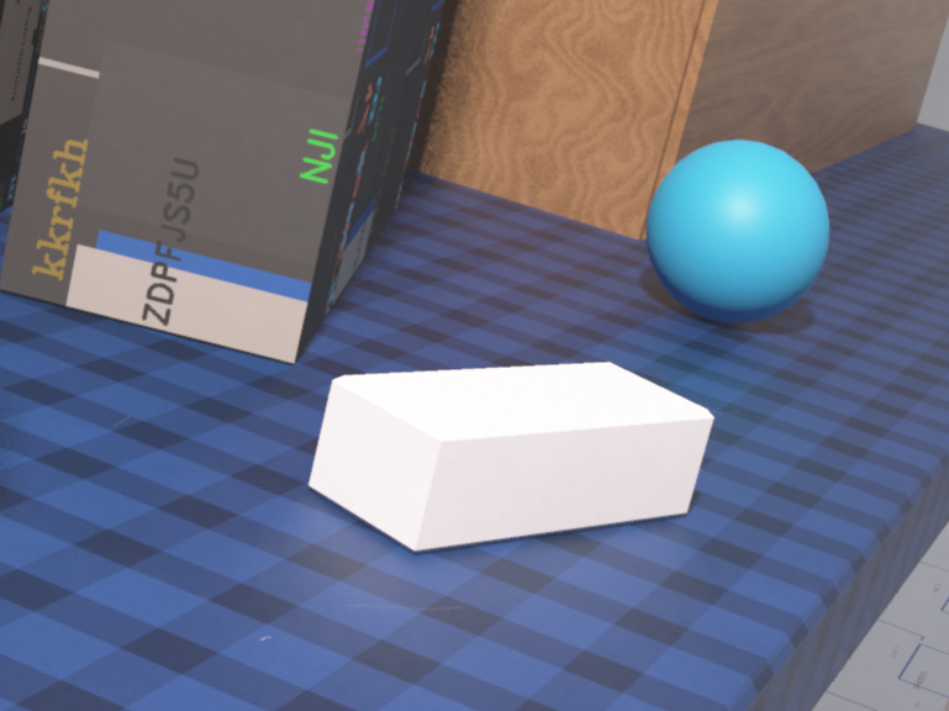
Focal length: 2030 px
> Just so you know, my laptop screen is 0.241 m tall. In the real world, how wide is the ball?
0.045 m
